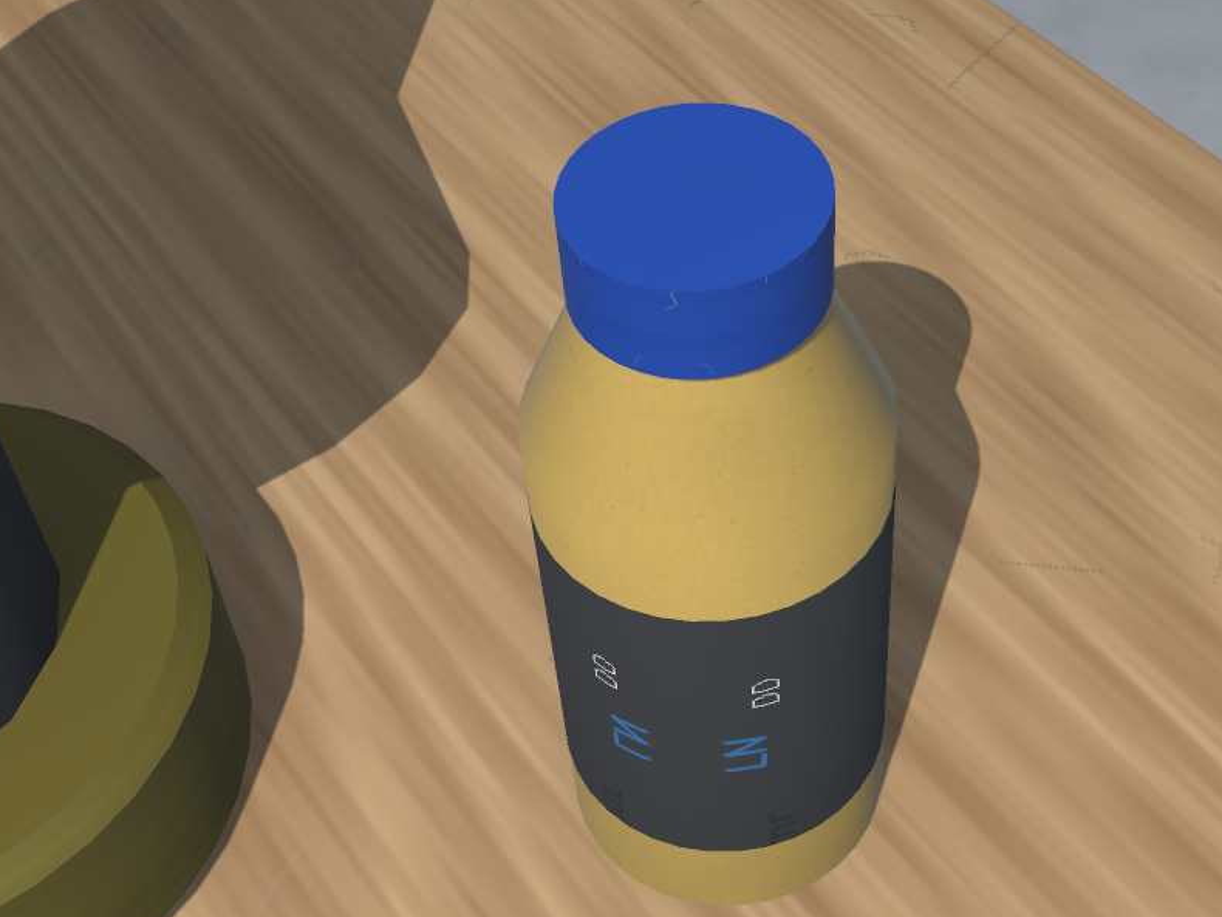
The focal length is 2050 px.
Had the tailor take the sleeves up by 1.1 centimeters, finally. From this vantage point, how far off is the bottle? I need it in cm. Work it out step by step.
Physical size ≈ 4.3 cm
Opposite edges: (532, 531), (895, 476)
Size in pixels = sqrt((895 - 532)^2 + (531 - 476)^2) = 367 px
Distance = focal length * physical size / size in pixels = 2050 * 4.3 / 367 = 24.0 cm
